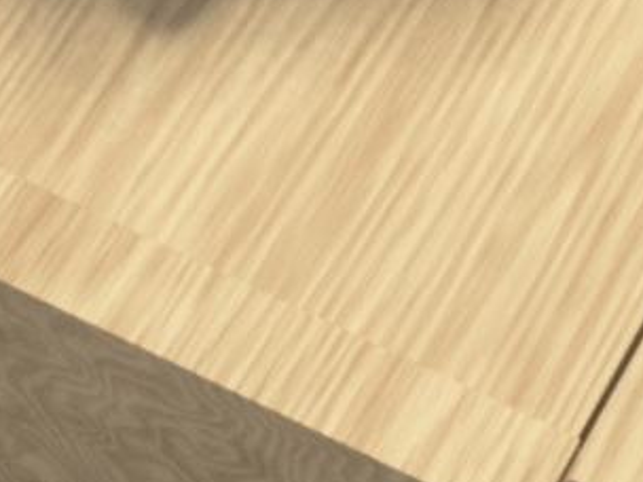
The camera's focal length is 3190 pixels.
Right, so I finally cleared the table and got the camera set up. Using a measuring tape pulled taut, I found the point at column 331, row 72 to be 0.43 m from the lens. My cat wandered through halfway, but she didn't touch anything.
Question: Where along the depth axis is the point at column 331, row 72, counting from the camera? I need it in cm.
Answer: 43

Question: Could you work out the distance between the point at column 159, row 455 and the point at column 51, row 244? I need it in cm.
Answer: 3.7

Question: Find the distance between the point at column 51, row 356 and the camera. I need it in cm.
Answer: 42.7

